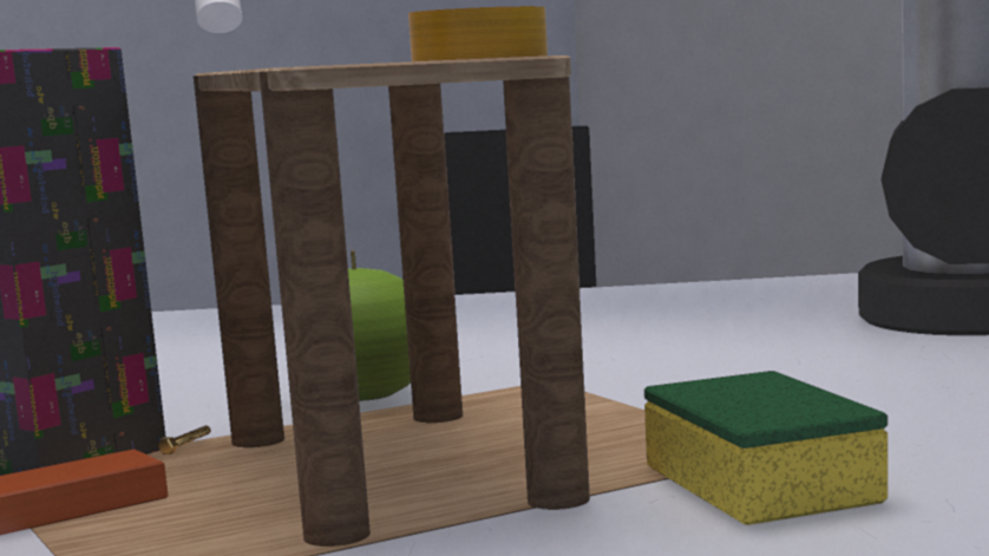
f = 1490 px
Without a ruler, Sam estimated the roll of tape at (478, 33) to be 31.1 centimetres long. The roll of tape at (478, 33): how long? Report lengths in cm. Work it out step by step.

Depth ≈ 58.0 cm
Edge pixels: (409, 36), (546, 30)
Apparent size = sqrt((546 - 409)^2 + (36 - 30)^2) = 137 px
Physical size = depth * apparent size / focal length = 58.0 * 137 / 1490 = 5.3 cm
